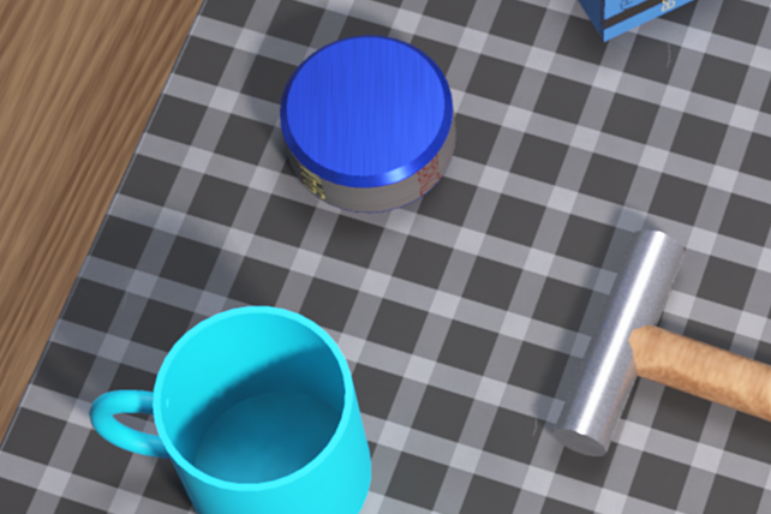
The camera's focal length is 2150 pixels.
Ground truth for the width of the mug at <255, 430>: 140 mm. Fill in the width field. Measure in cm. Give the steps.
Real size ≈ 14.0 cm (from the question)
There's nothing to calculate: the width is 14.0 cm.
